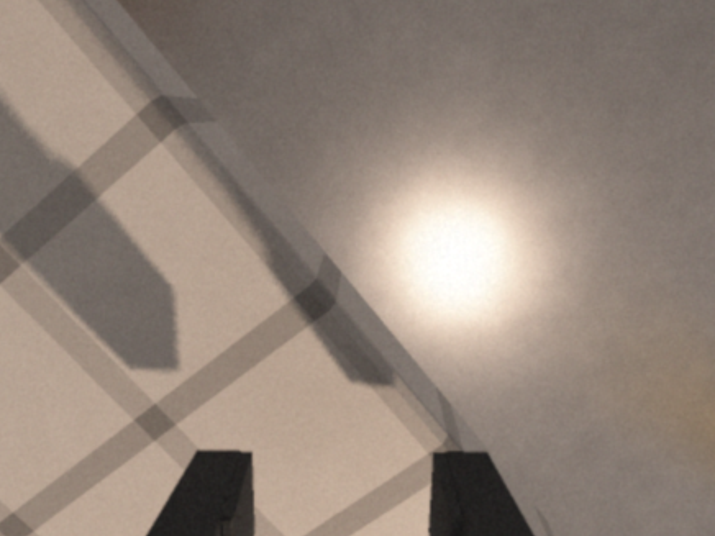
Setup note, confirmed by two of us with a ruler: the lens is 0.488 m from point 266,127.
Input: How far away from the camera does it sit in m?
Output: 0.488 m
